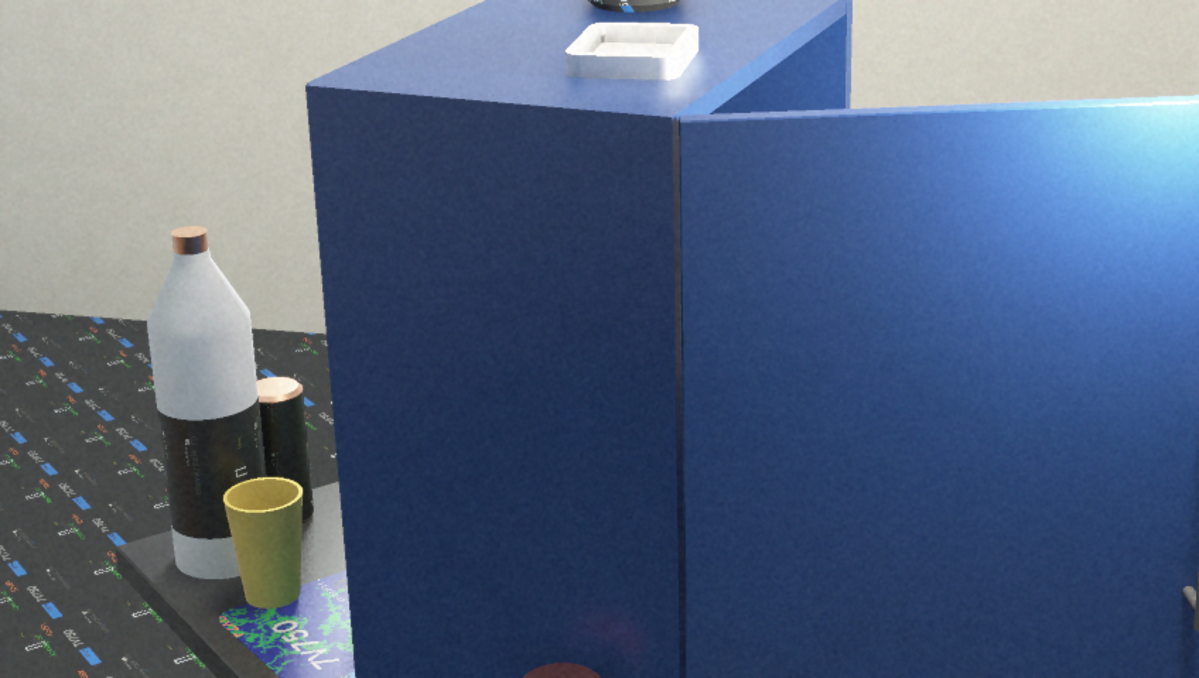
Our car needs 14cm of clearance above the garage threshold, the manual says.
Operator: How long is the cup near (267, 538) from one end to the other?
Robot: 11cm
